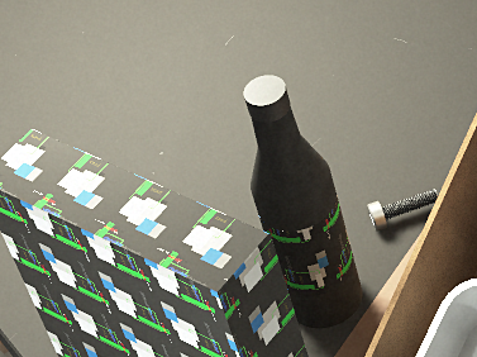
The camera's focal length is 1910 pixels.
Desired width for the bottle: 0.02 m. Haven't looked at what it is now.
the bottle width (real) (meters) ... 0.06
